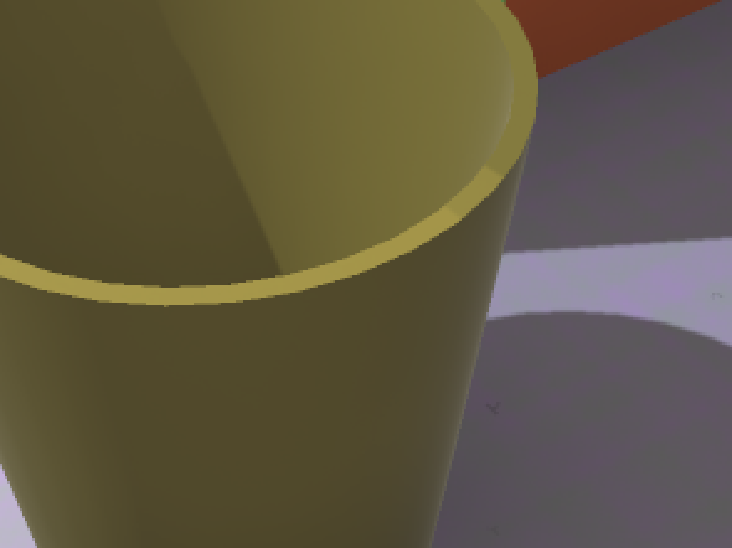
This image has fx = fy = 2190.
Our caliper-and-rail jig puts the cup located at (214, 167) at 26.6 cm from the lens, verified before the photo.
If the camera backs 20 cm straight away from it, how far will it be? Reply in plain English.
That would be 46.6 cm.
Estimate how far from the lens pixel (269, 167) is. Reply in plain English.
Pixel (269, 167) is at a depth of 26.6 cm.
